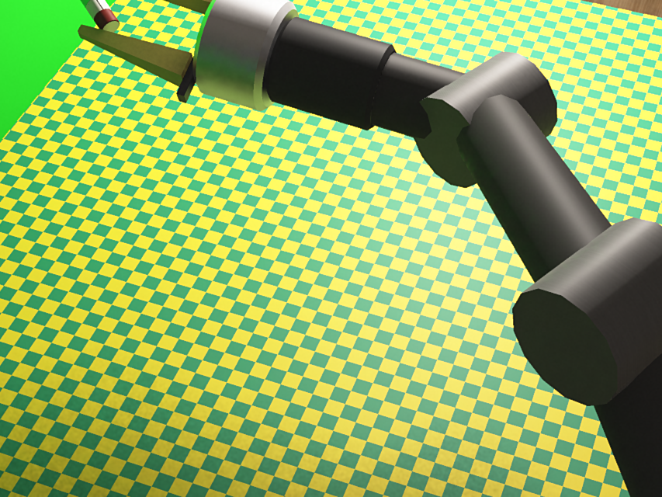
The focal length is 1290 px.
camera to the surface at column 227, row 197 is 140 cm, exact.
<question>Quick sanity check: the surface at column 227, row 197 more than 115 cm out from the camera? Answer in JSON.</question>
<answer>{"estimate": true}</answer>
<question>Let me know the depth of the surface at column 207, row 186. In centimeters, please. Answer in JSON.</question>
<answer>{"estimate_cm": 141}</answer>
